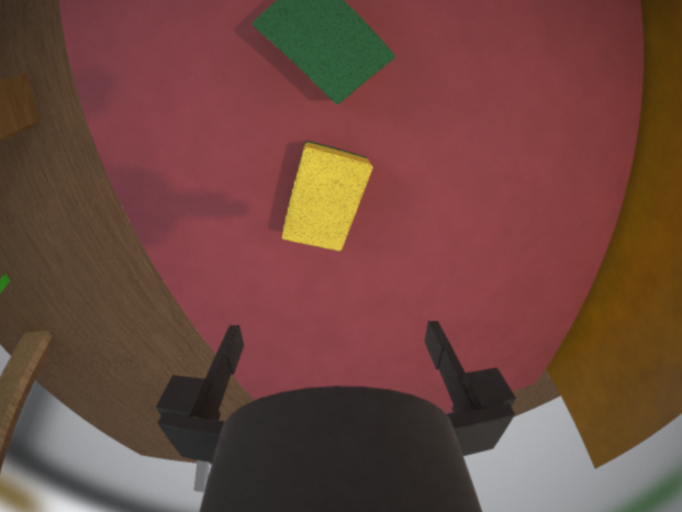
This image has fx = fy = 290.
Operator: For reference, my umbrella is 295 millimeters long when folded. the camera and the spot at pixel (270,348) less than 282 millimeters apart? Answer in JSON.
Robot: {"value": false}
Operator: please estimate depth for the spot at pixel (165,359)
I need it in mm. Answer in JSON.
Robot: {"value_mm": 1770}
